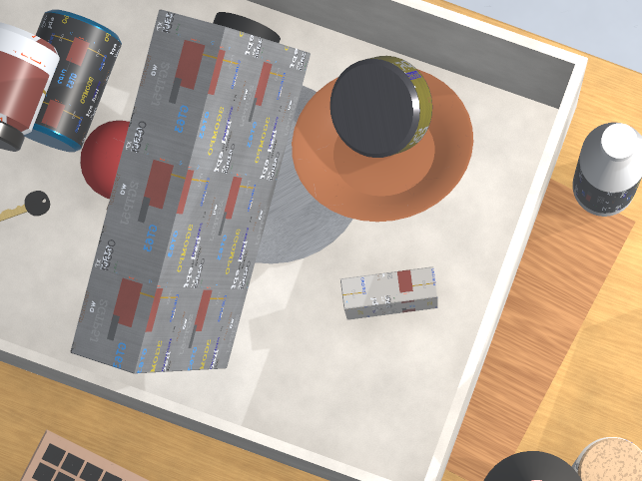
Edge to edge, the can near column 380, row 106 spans 0.09 metres.
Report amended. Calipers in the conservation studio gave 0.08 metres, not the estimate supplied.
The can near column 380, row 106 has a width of 0.08 metres.
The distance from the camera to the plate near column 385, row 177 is 1.74 metres.
